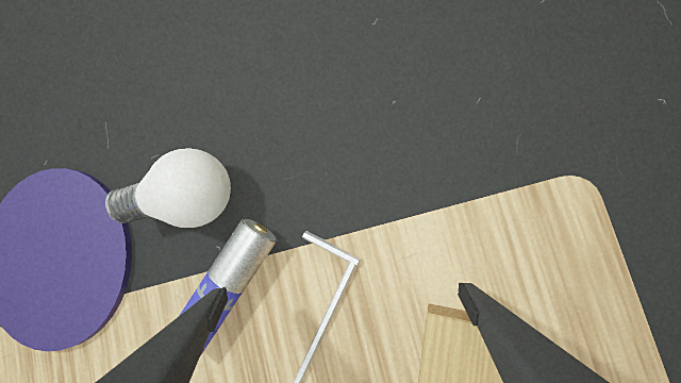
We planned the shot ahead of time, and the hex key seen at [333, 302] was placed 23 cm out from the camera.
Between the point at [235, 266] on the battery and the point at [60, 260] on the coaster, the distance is 15.4 cm.
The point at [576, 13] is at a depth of 21.7 cm.
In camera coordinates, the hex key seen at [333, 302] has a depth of 23 cm.
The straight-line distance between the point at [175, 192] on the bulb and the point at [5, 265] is 19 cm.
